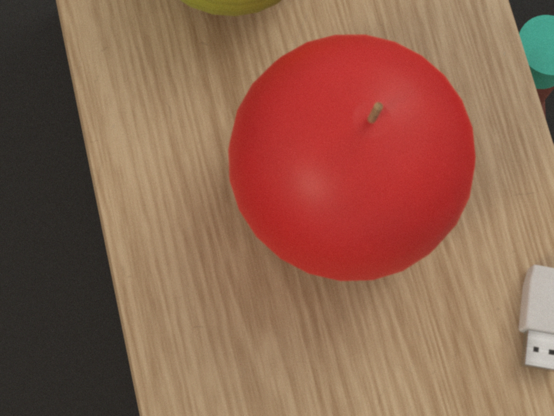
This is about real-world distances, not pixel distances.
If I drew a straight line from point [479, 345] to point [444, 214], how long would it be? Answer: 6.7 cm
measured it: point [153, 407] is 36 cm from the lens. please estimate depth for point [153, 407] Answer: 36 cm
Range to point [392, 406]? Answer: 36.8 cm
